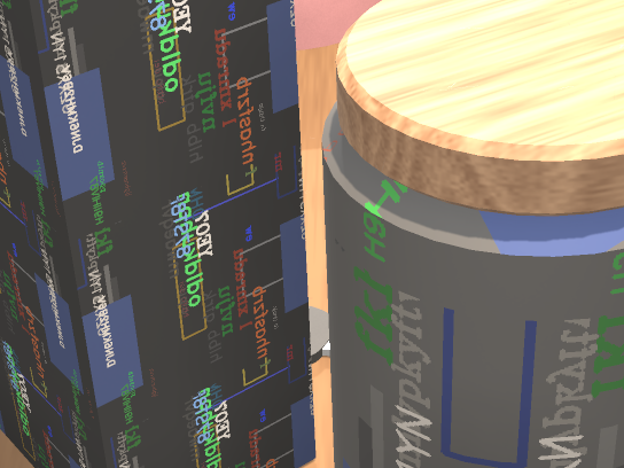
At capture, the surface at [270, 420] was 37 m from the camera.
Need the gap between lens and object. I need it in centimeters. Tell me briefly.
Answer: I think there's been a mix-up: it looks like 37.4 cm, not 37 m.
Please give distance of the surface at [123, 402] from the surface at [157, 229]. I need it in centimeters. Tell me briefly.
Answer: Roughly 4.6 cm in a straight line.
